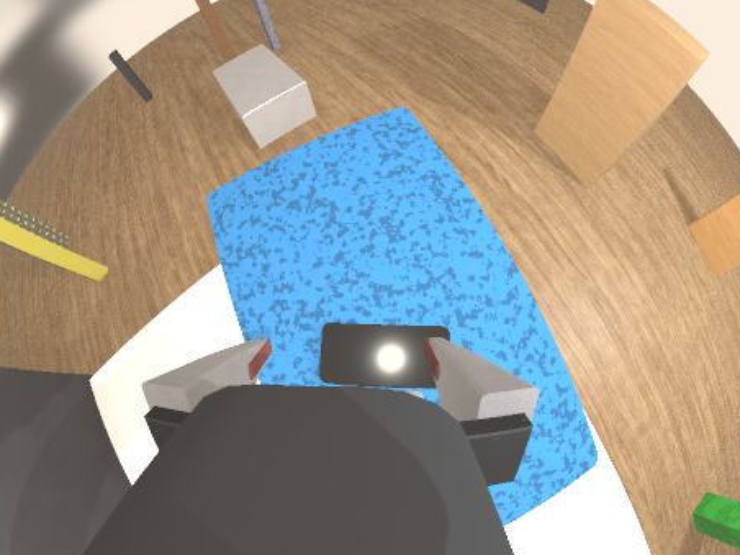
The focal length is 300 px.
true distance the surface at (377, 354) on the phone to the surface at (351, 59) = 1.97 meters
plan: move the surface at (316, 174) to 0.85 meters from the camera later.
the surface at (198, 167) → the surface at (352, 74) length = 1.07 meters
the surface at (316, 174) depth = 0.44 meters
